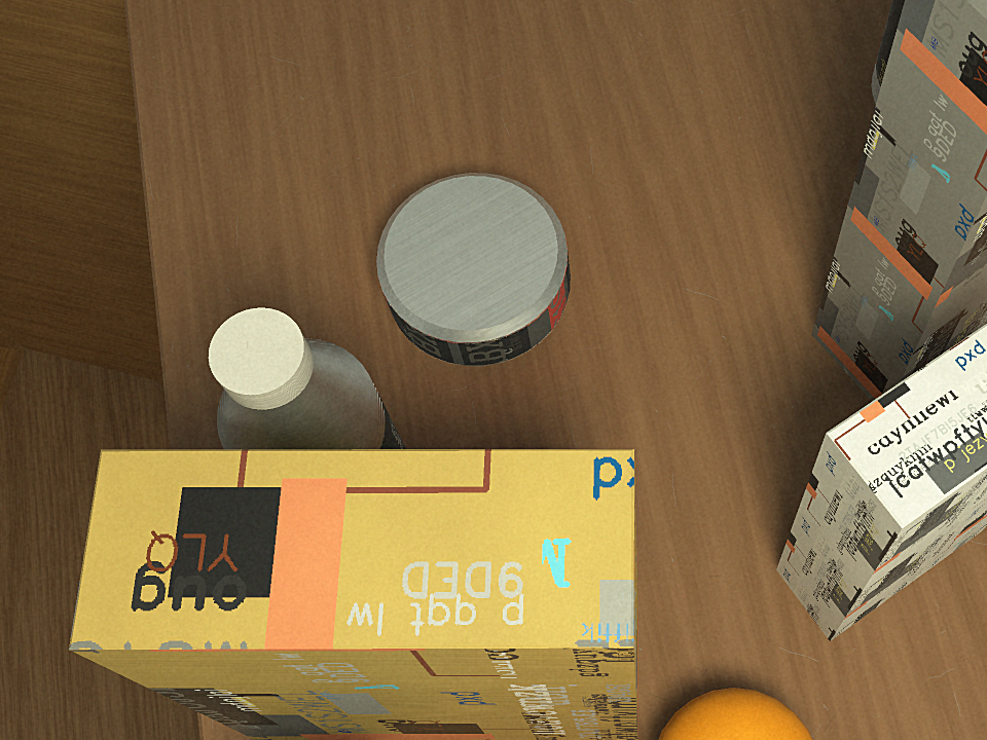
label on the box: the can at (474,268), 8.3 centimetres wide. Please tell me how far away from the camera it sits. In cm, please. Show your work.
Real size ≈ 8.3 cm (your figure)
Opposite edges: (386, 299), (564, 239)
Apparent size = sqrt((564 - 386)^2 + (299 - 239)^2) = 188 px
Focal length ≈ 1360 px
Depth = focal length * real size / apparent size = 1360 * 8.3 / 188 = 60.0 cm
